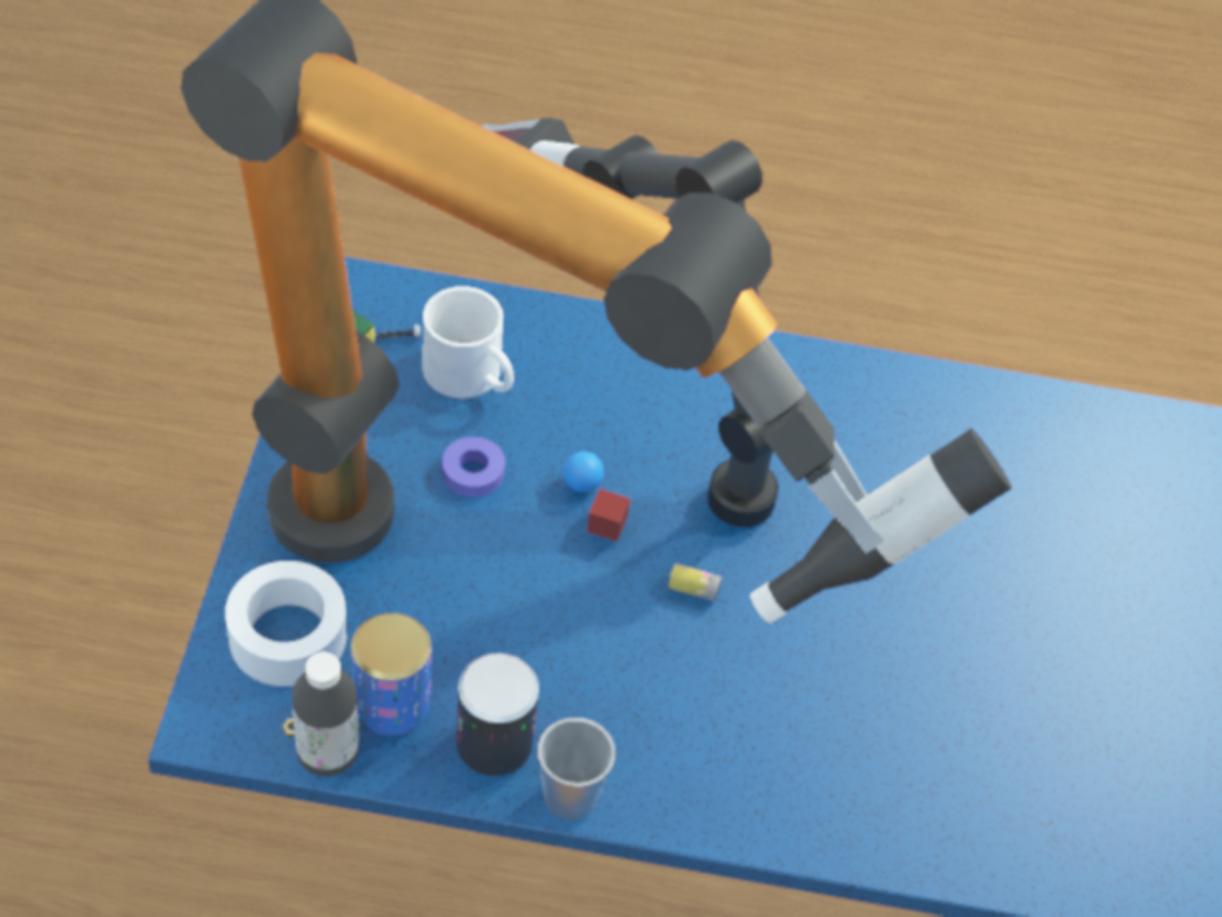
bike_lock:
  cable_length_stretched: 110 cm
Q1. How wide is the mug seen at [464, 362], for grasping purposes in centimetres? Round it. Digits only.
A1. 9

